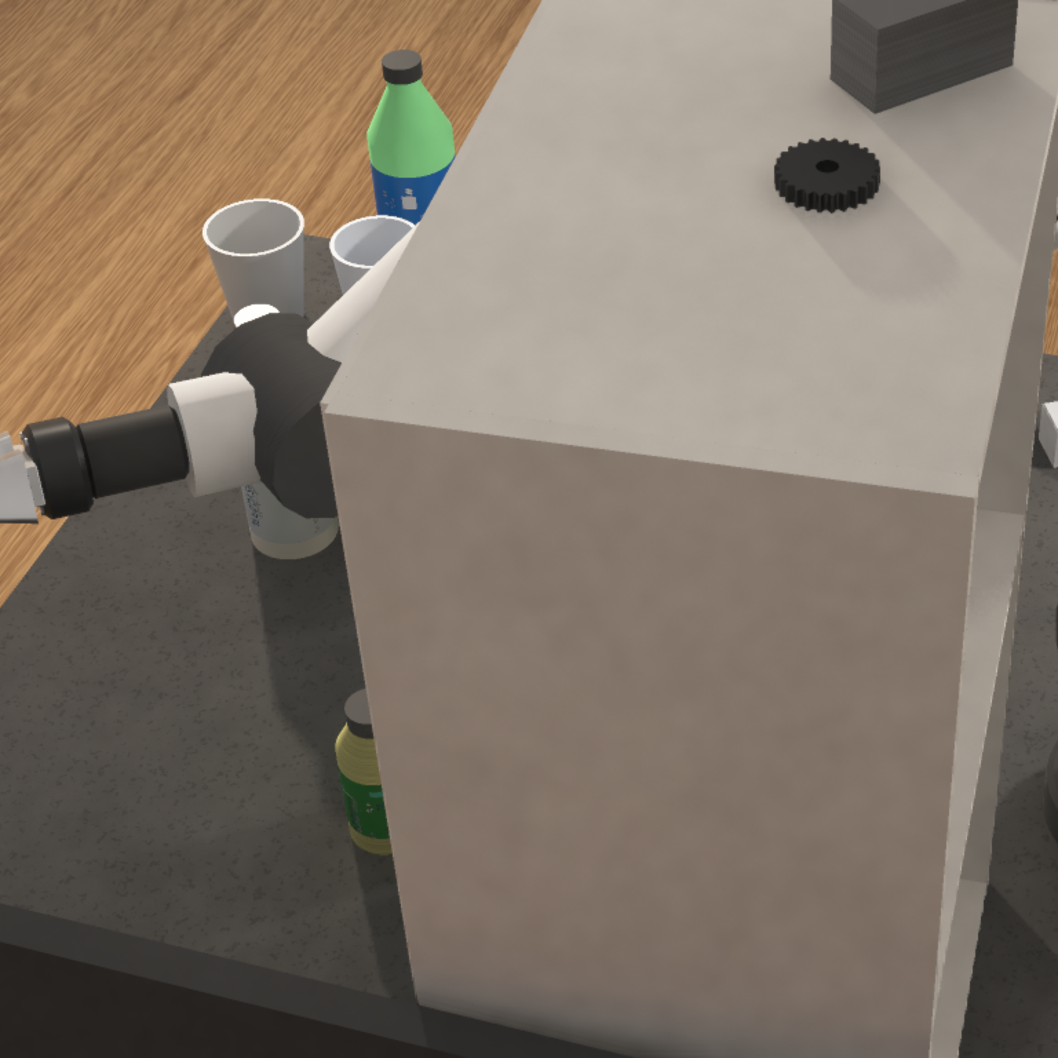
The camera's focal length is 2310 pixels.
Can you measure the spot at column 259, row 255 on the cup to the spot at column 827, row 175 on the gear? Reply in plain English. That's roughly 960 millimetres.
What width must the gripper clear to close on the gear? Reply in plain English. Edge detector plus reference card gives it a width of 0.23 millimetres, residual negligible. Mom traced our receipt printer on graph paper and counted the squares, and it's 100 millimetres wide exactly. It looks closer to 40 millimetres, so I'd double-check that 0.23 millimetres.
